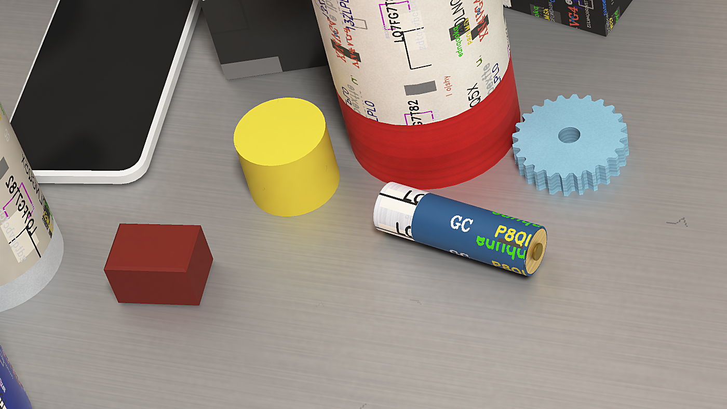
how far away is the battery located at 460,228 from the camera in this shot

0.727 m

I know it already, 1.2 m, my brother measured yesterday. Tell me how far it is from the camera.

1.2 m

